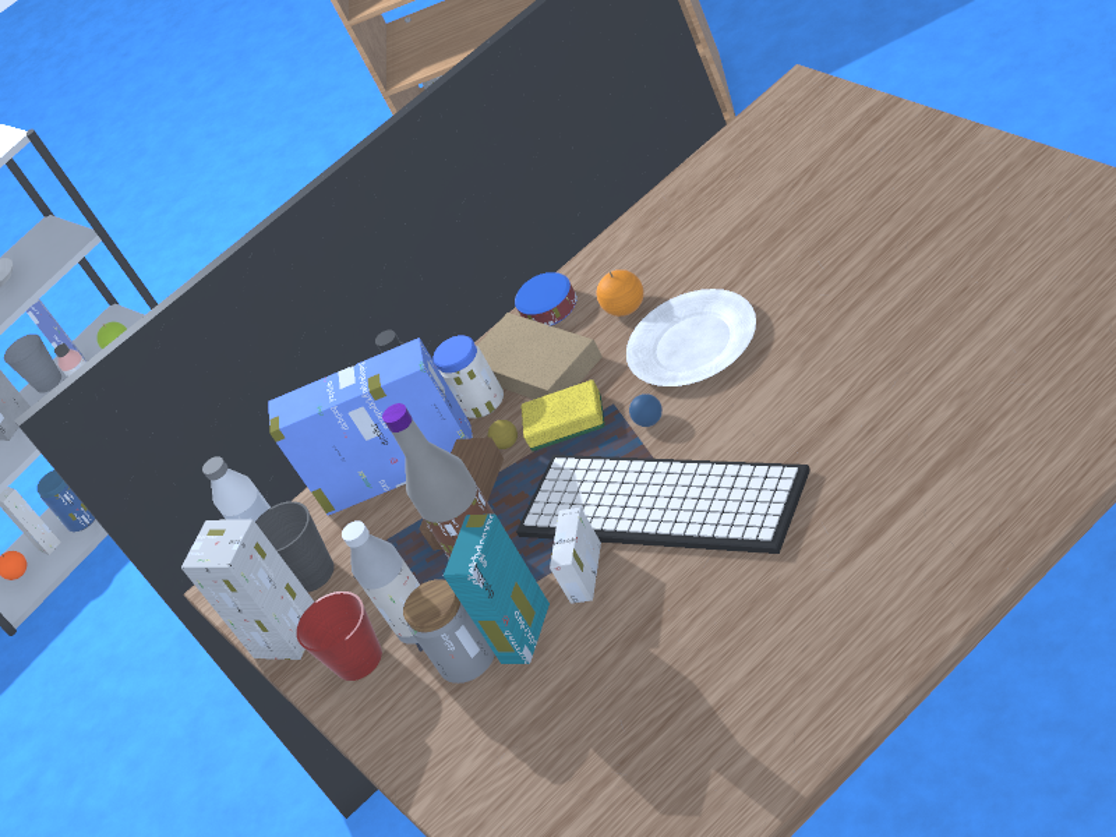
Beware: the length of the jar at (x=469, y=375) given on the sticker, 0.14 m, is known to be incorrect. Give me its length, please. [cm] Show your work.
Distance from the camera ≈ 244.2 cm
Edge pixels: (447, 339), (490, 412)
Apparent size = √((490 - 447)² + (412 - 339)²) = 85 px
Focal length ≈ 1800 px
True size = distance from the camera · apparent size / focal length = 244.2 · 85 / 1800 = 11.5 cm
